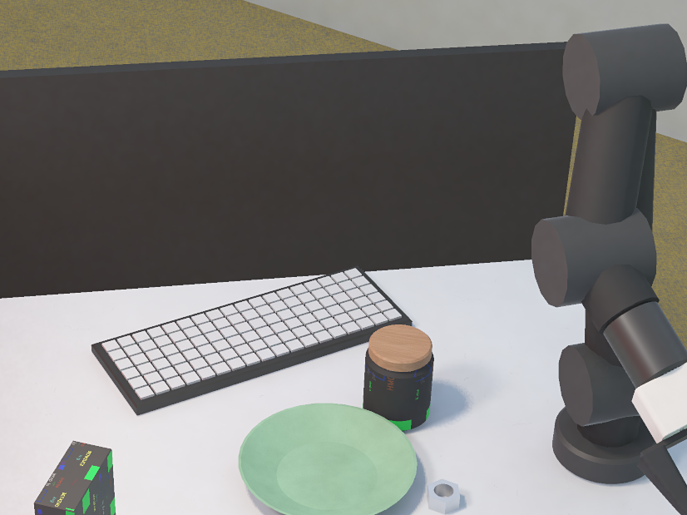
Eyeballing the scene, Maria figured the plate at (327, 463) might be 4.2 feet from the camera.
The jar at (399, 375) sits 5.9 feet from the camera.
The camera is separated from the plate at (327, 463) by 5.9 feet.
